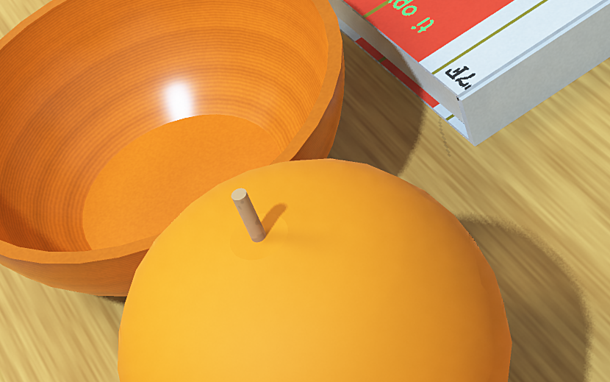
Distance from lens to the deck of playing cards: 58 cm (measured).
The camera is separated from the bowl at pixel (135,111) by 34.7 cm.
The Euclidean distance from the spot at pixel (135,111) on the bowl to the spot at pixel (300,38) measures 4.9 cm.
